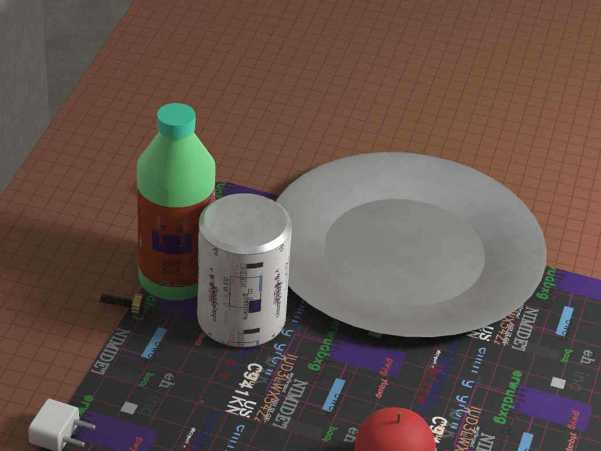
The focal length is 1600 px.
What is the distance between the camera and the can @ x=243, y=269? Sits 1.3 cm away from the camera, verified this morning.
1.3 cm can't be right. It looks like about 1.26 meters.
